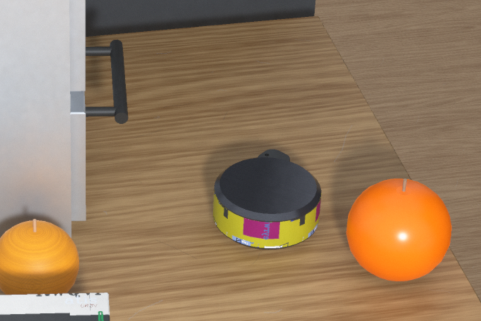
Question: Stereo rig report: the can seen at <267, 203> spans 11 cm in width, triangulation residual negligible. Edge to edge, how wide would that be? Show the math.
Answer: True size ≈ 11.0 cm, as given
So the width is 11.0 cm.
